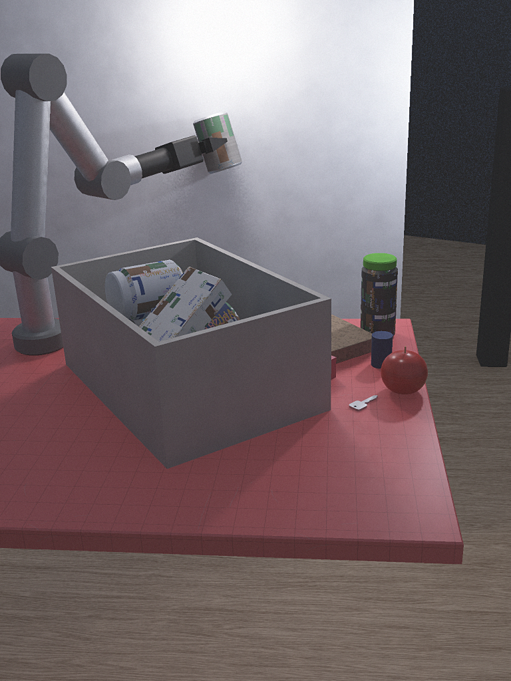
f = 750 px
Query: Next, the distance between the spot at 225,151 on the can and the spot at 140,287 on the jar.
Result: 55.5cm
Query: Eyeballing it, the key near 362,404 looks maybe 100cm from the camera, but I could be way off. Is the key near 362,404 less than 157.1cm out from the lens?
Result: yes
